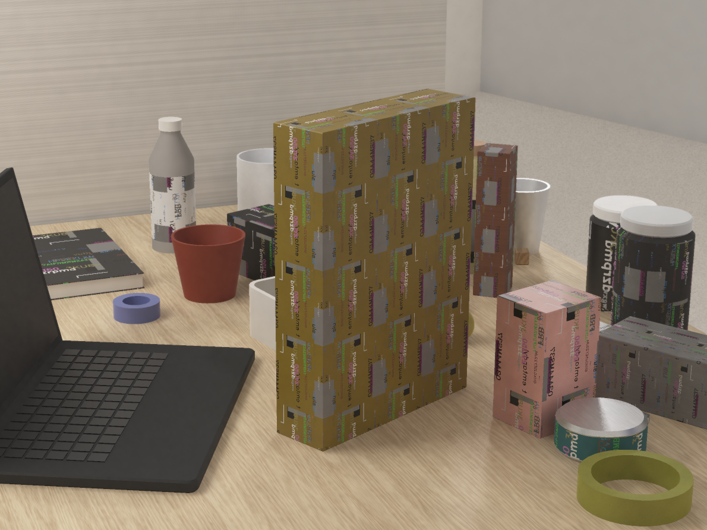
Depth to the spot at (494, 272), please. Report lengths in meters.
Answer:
1.77 m
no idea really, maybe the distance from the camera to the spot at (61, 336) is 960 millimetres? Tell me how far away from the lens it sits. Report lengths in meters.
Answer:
1.65 m
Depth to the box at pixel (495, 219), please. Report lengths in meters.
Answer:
1.75 m
